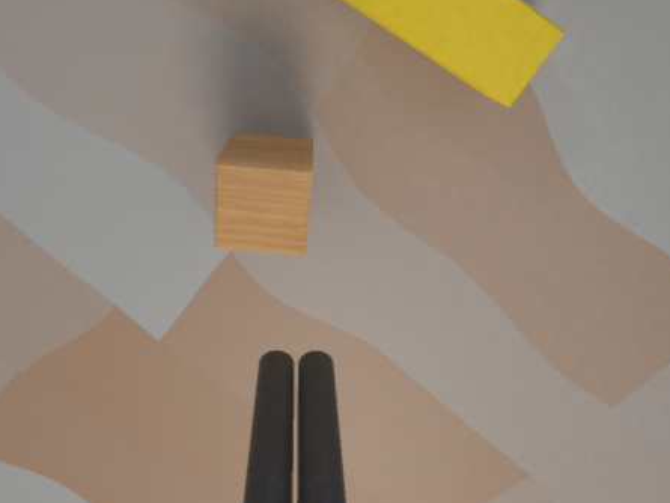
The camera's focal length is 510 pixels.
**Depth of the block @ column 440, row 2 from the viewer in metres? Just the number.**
0.149

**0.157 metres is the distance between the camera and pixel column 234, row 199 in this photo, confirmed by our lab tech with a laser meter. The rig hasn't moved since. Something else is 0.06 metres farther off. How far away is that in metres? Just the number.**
0.217

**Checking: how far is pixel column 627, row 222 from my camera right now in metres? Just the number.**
0.21

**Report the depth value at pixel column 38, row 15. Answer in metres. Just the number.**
0.168

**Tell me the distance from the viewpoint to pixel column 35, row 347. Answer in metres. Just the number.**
0.224

